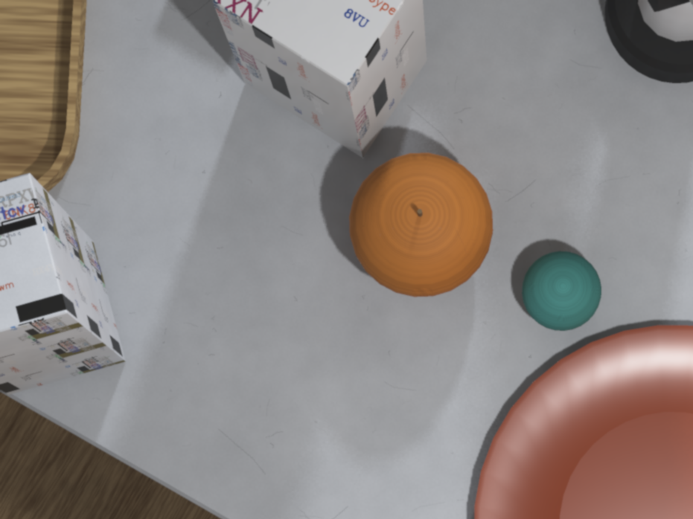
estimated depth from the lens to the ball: 1.44 m.
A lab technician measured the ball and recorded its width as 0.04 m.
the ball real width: 0.04 m.
